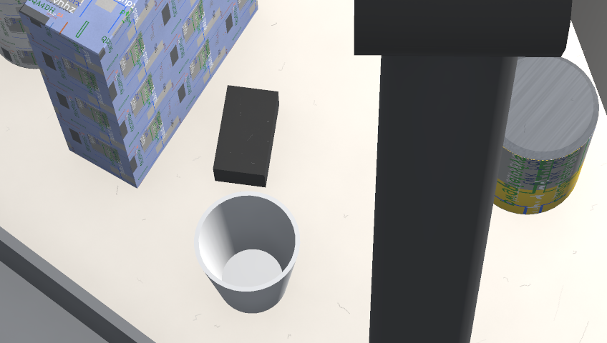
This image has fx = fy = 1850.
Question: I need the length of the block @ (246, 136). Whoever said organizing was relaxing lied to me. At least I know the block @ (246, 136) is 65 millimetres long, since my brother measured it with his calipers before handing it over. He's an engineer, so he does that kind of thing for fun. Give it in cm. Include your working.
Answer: Actual size ≈ 6.5 cm (given)
Answer: 6.5 cm
